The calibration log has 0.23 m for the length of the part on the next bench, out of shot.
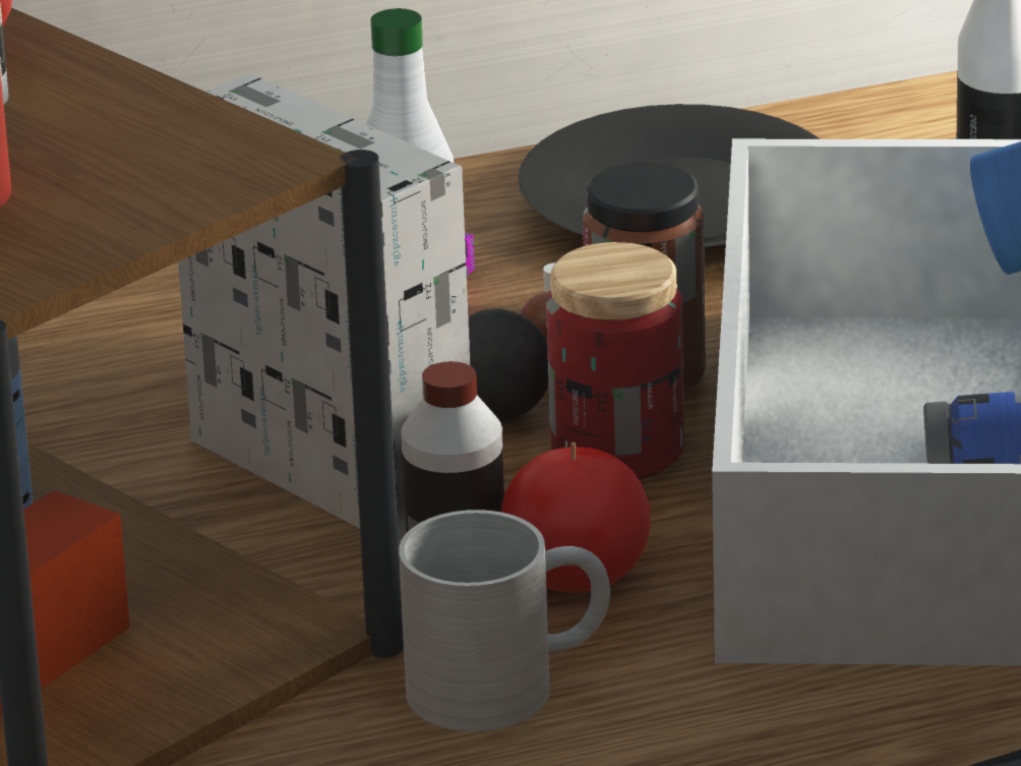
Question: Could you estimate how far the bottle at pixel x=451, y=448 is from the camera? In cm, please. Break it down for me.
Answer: Physical span ≈ 8.3 cm
Edges: (447, 361), (455, 510)
Span in the image = √((455 - 447)² + (510 - 361)²) = 149 px
Focal length ≈ 4620 px
Distance = focal length · physical span / span in the image = 4620 · 8.3 / 149 = 257.4 cm
